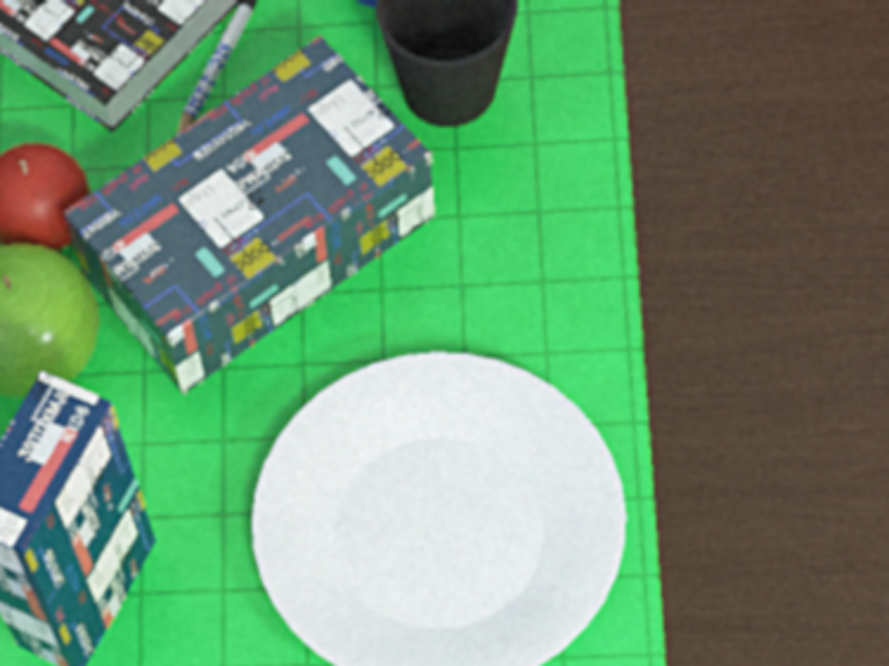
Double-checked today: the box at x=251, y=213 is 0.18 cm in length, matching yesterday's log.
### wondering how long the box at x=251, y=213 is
Roughly 0.18 m. The 0.18 cm figure must have the wrong number or unit.

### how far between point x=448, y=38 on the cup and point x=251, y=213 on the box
roughly 0.18 m

